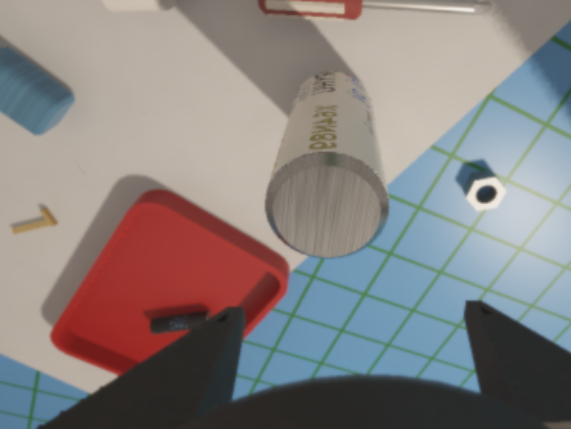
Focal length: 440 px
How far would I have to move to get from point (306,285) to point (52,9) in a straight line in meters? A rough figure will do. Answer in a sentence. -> Going straight from point (306,285) to point (52,9) covers 0.26 m.
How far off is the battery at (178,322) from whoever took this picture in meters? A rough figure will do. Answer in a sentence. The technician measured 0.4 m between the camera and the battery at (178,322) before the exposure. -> Along the camera's viewing axis, the battery at (178,322) is 0.4 m out.
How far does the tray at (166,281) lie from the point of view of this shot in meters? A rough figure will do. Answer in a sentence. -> The tray at (166,281) has a depth from the camera of 0.39 m.
